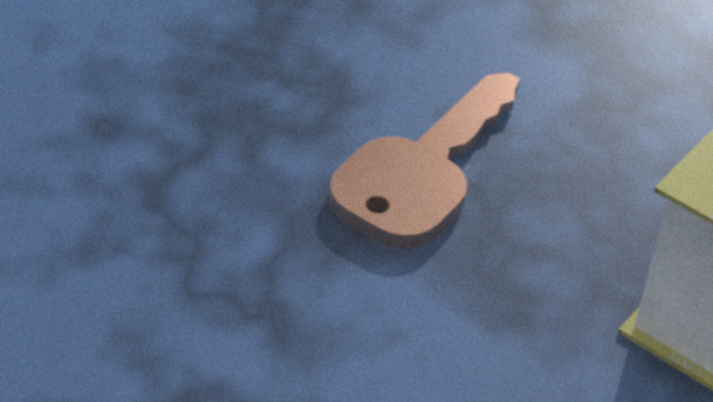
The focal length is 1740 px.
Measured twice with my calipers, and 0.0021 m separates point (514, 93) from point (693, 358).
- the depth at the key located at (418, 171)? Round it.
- 0.29 m.
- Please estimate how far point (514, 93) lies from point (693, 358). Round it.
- 0.0021 m can't be right. It looks like about 0.06 m.
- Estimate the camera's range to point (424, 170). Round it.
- 0.29 m.
